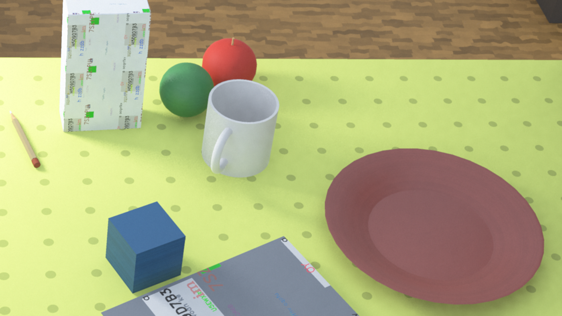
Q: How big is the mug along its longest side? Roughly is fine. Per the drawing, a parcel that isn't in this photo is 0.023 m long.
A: ~0.1 m
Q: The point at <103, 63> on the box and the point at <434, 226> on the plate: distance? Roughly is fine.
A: ~0.4 m
